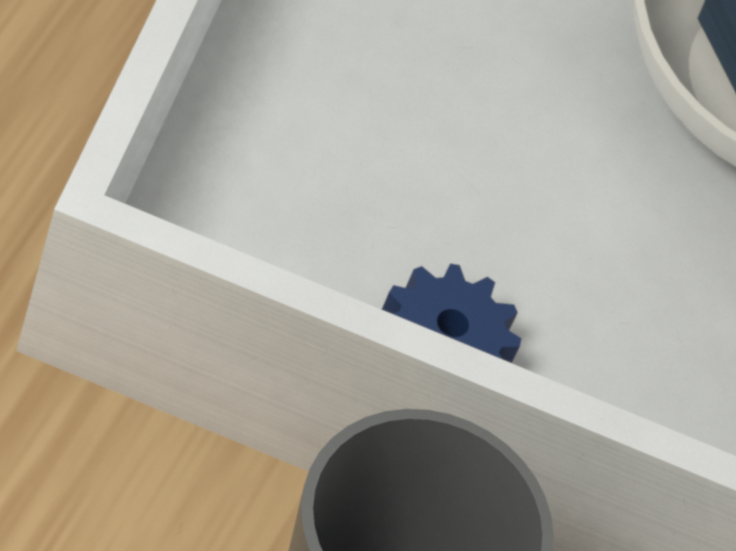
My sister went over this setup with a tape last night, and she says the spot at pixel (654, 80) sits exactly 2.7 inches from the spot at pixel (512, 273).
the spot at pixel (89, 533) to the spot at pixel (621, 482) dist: 5.3 inches
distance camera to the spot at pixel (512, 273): 37.4 inches
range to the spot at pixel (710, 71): 39.3 inches
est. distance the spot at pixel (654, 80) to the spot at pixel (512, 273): 2.7 inches
